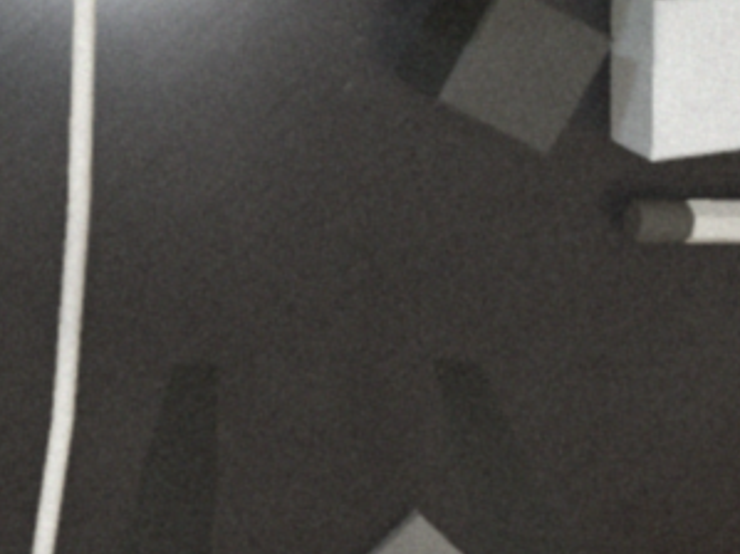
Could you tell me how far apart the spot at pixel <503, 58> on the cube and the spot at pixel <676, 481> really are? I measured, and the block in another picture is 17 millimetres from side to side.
144 millimetres or so.
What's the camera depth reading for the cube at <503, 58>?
It's 268 millimetres away.
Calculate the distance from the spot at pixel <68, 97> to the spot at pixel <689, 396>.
Roughly 181 millimetres in a straight line.
